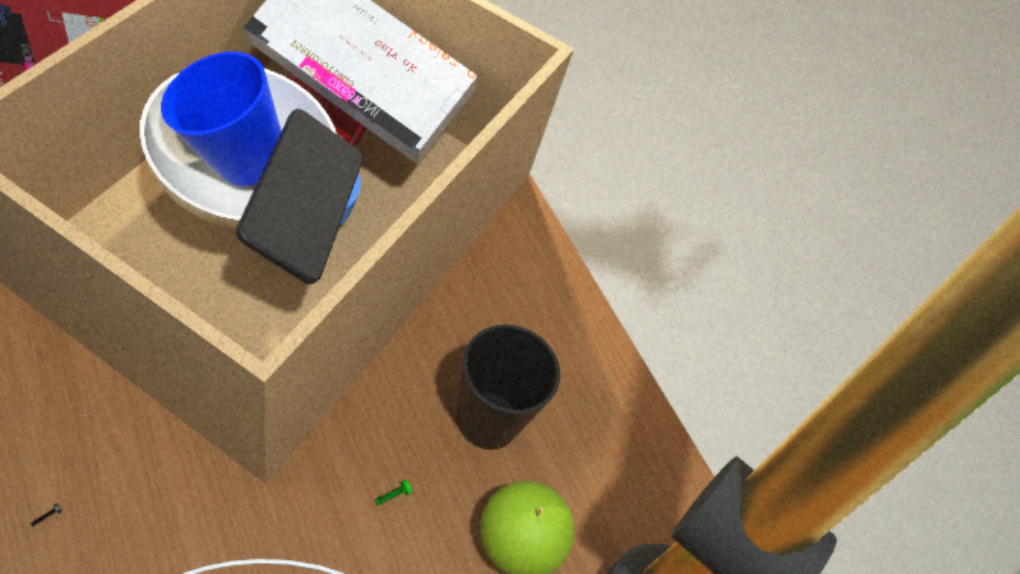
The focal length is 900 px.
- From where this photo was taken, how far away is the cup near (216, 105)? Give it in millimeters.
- 738 millimeters
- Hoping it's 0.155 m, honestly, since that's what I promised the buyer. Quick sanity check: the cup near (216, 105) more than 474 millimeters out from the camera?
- yes
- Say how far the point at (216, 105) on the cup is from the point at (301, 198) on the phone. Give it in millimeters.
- 129 millimeters
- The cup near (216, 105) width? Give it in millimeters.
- 96 millimeters
